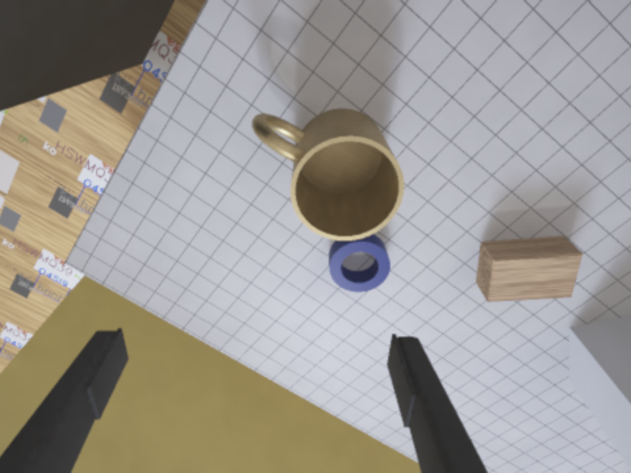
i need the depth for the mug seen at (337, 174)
~32.9 centimeters
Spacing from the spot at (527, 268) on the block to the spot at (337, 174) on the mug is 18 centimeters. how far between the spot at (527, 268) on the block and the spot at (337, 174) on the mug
18 centimeters
